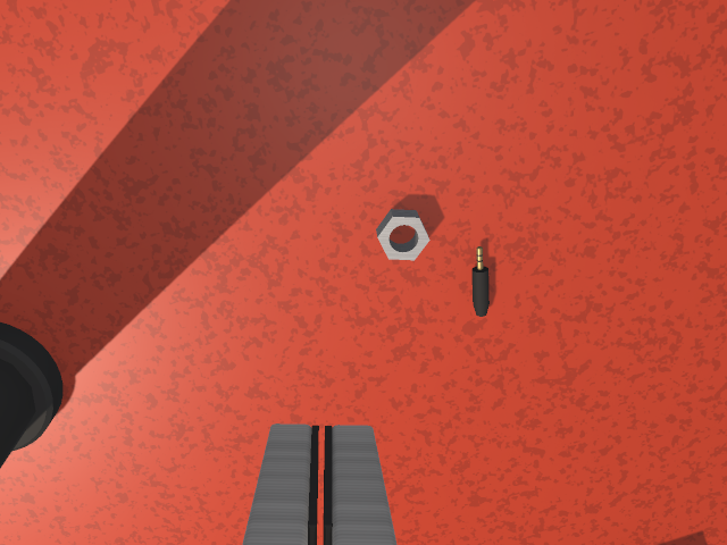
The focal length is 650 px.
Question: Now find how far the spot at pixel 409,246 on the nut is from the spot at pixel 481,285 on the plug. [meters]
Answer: Approx. 0.049 m.

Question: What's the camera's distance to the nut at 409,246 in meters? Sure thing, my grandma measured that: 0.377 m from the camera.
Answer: 0.377 m.

